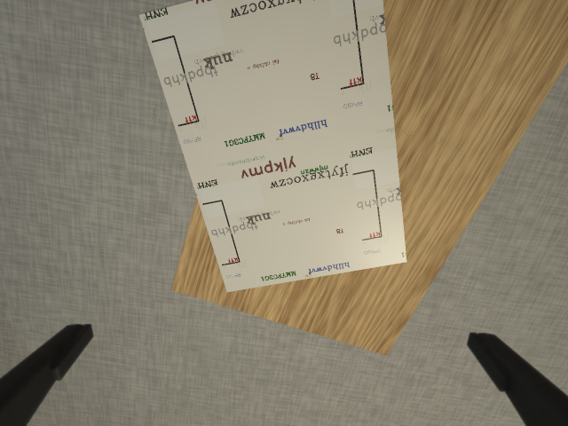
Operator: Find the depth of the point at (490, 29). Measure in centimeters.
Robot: It's roughly 31cm from the lens.
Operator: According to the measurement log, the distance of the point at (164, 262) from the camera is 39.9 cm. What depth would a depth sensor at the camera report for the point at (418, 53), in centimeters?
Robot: 31.7cm.
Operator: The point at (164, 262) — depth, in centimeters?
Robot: 39.9cm.
